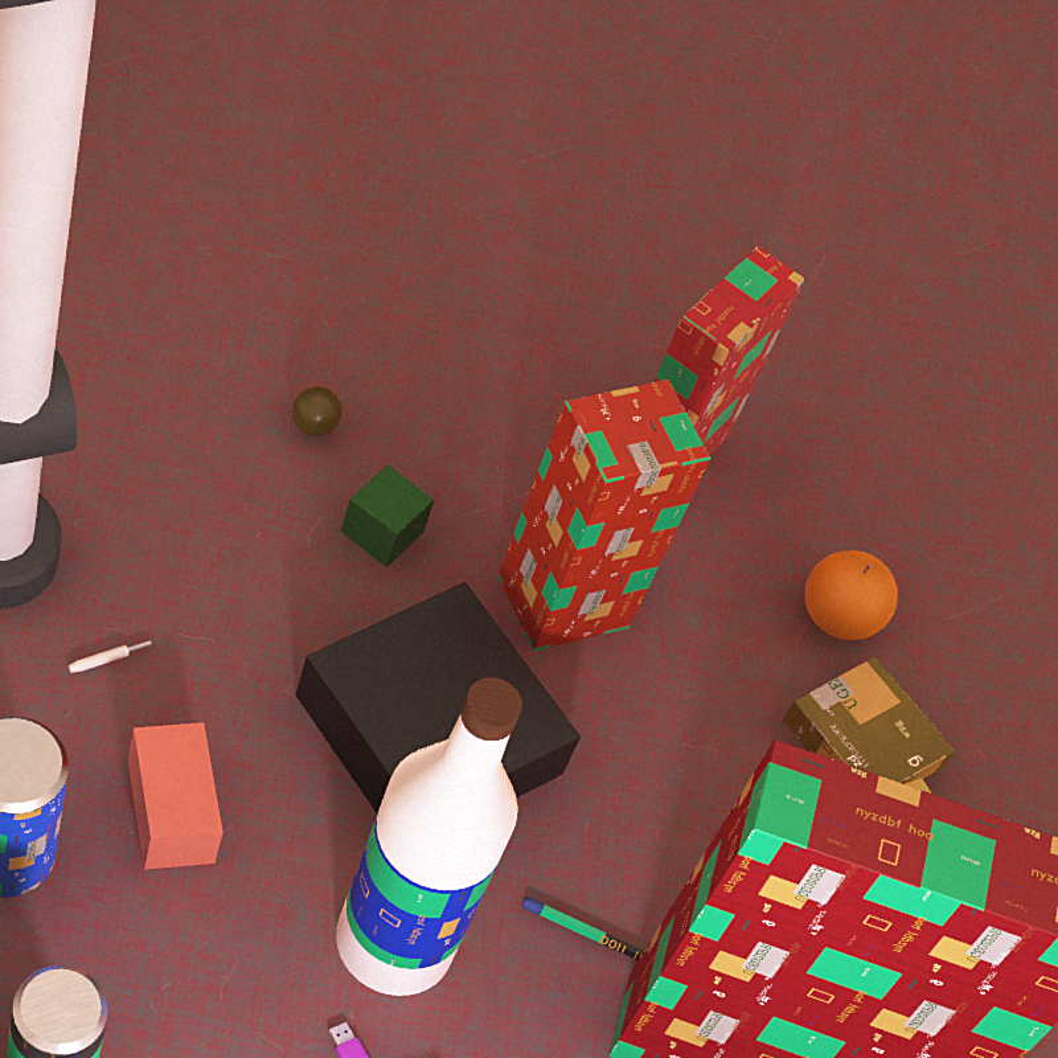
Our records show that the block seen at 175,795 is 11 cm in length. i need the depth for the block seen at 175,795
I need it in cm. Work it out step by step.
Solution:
True span ≈ 11.0 cm (as stated)
Edge pixels: (164, 726), (185, 865)
Span in the image = √((185 - 164)² + (865 - 726)²) = 141 px
Focal length ≈ 2510 px
Depth = focal length · true span / span in the image = 2510 · 11.0 / 141 = 195.8 cm
